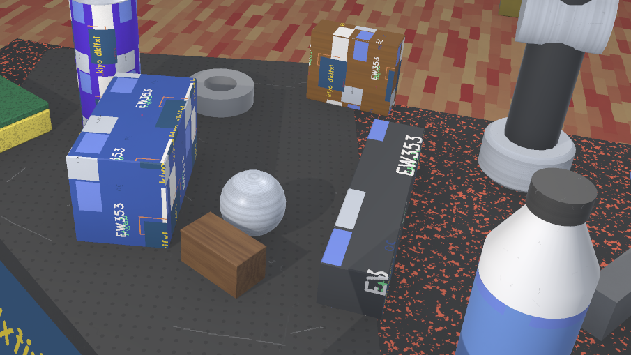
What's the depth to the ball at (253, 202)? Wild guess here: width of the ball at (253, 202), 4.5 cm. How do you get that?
Physical size ~ 4.7 cm
Opposite edges: (225, 184), (282, 218)
Size in pixels = sqrt((282 - 225)**2 + (218 - 184)**2) = 66 px
Focal length ~ 720 px
Depth = focal length * physical size / size in pixels = 720 * 4.7 / 66 = 51.3 cm
